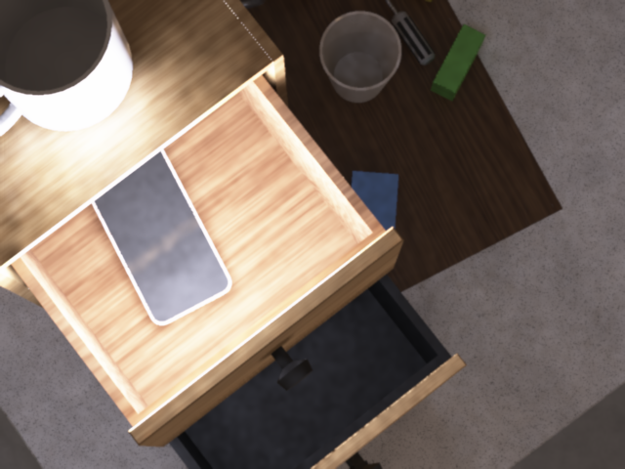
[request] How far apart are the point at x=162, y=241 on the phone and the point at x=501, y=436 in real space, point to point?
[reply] 61.4 centimeters
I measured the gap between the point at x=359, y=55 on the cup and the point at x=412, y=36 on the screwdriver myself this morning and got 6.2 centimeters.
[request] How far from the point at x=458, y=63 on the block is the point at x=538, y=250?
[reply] 22.2 centimeters
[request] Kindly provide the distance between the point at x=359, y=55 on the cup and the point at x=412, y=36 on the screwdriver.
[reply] 6.2 centimeters
